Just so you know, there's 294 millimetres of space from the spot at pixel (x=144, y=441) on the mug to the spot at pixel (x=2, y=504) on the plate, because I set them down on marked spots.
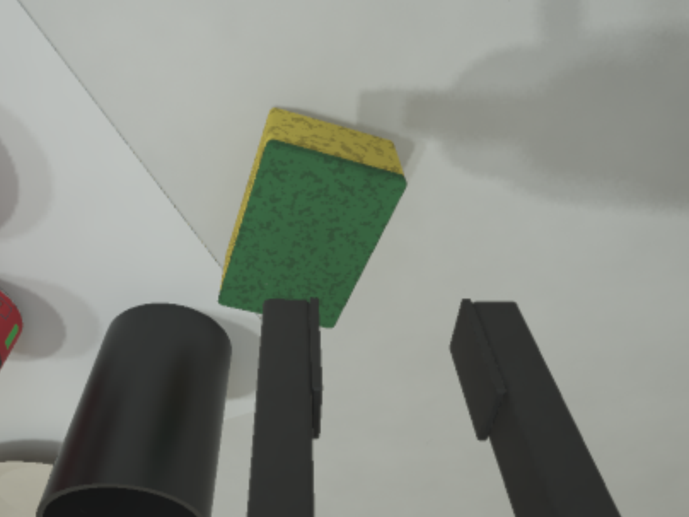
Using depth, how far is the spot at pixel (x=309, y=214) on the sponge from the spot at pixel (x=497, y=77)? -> 99 millimetres
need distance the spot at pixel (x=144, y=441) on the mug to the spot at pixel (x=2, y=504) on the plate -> 294 millimetres
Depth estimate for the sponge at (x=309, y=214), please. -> 214 millimetres
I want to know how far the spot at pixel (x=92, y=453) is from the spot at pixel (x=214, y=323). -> 96 millimetres
